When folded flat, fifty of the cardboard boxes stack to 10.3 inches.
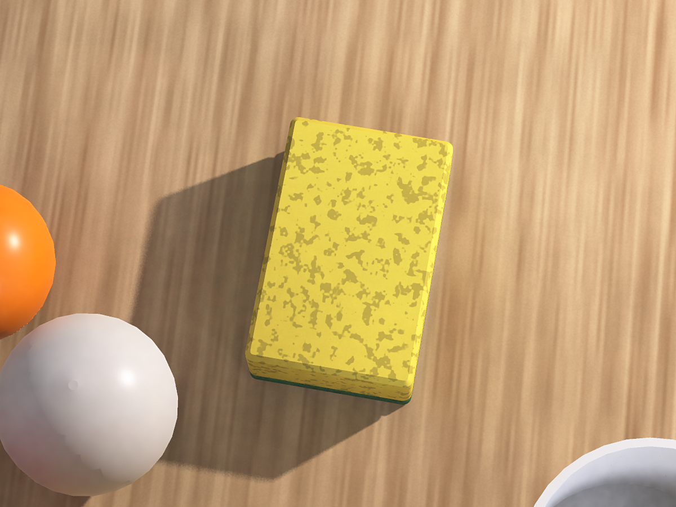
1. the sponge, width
2.5 inches
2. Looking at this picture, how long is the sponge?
4 inches
